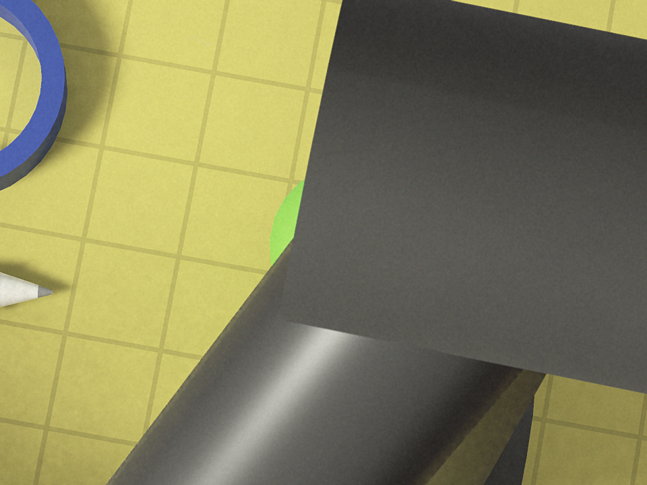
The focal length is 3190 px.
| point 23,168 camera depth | 1.342 metres. |
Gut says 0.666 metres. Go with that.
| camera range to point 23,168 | 1.342 metres. |
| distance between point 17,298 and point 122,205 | 0.062 metres. |
